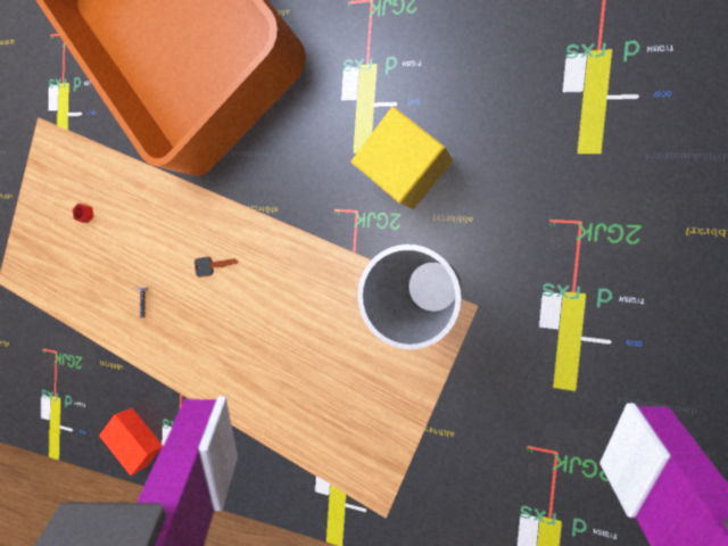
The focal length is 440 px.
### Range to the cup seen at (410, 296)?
14.9 inches

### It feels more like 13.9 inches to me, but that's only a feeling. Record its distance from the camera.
14.9 inches

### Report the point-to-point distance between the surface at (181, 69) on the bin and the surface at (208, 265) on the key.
7.9 inches

